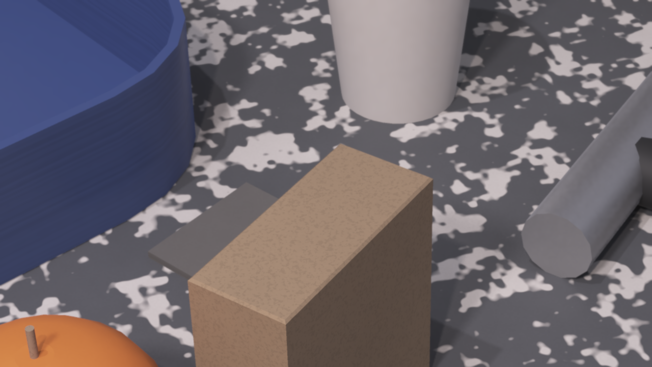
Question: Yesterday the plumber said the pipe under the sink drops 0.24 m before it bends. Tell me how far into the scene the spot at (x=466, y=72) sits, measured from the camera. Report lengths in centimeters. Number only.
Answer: 67.7

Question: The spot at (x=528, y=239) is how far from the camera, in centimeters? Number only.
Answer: 57.3

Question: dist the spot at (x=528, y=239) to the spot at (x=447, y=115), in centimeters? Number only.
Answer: 9.5

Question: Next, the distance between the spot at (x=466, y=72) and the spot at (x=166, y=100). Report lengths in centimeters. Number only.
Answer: 14.1

